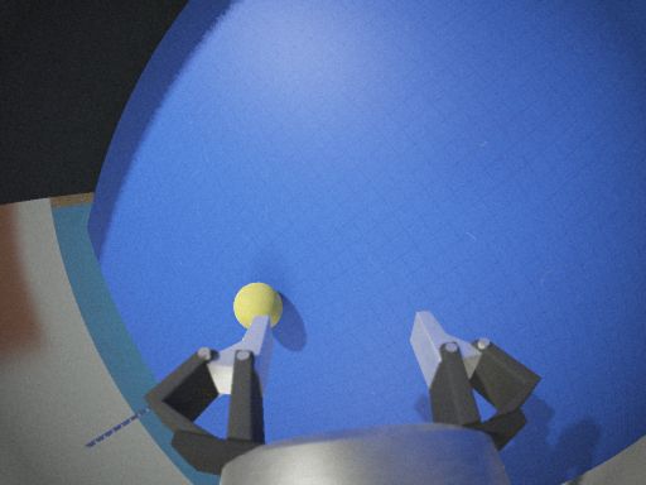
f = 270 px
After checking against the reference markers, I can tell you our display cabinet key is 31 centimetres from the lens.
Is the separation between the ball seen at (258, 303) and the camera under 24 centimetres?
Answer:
Yes.
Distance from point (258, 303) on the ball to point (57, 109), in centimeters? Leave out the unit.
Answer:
54
